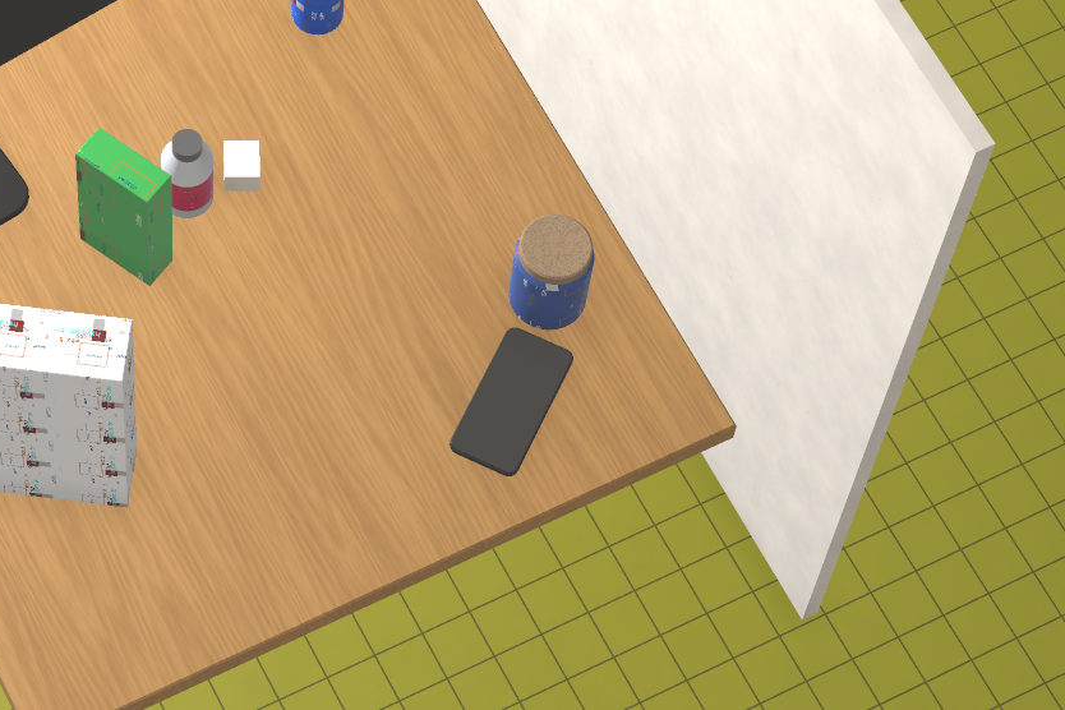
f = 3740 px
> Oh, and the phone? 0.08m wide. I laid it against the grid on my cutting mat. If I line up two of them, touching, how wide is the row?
It works out to 0.16m.
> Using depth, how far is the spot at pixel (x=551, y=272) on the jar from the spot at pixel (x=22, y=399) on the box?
It comes to 0.61m.
